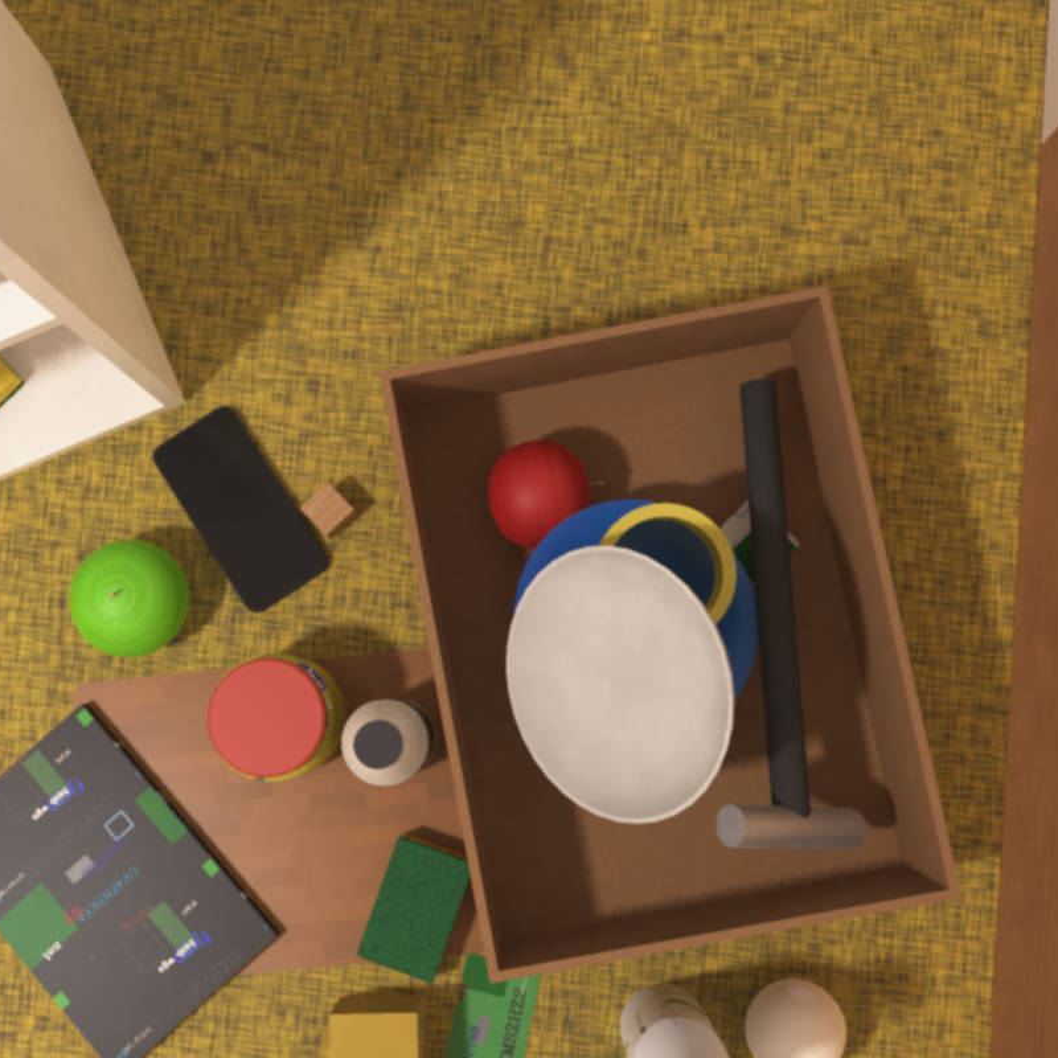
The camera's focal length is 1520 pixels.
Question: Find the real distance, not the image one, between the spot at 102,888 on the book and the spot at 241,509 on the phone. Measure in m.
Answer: 0.287 m

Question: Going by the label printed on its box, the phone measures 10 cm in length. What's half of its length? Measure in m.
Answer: 0.05 m

